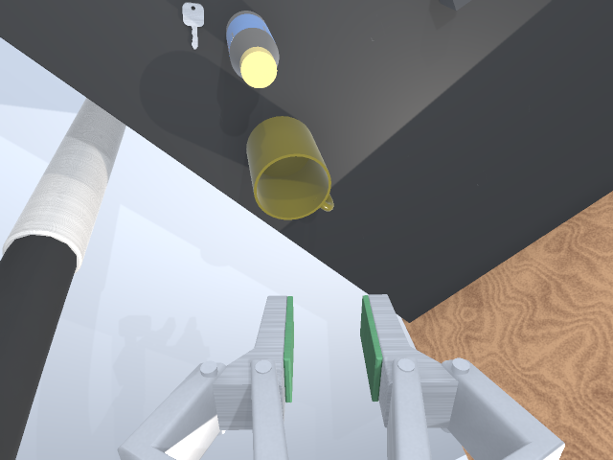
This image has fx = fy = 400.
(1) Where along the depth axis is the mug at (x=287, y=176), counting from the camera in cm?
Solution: 53 centimeters
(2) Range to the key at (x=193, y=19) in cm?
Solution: 39.4 centimeters
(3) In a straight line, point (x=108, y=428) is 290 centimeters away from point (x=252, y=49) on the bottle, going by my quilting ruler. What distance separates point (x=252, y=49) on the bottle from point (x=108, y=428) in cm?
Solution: 290 centimeters
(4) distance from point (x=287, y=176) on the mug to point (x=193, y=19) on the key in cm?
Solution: 22.2 centimeters
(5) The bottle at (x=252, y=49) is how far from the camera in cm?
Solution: 34.2 centimeters
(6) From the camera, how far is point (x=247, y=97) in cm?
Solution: 48.1 centimeters
